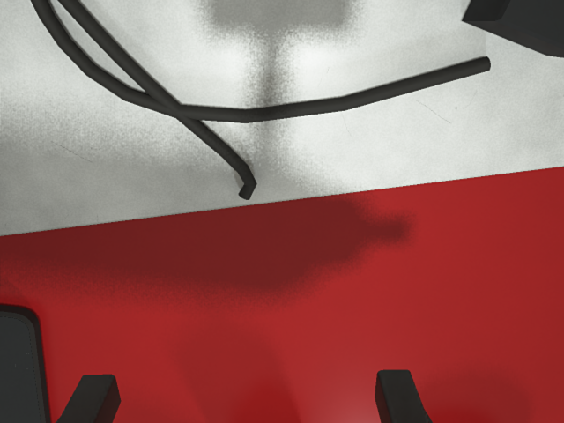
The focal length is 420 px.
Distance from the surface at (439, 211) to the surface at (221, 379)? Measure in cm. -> Approximately 15.8 cm.
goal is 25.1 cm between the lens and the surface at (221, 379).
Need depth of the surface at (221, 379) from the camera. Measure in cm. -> Approximately 25.2 cm.
